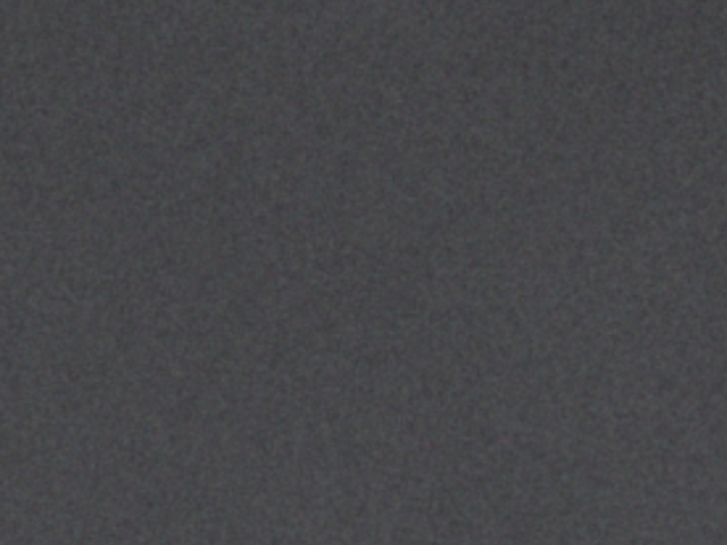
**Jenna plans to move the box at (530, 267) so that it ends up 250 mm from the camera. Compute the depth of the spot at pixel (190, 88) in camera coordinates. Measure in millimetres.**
233

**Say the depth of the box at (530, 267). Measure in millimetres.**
221

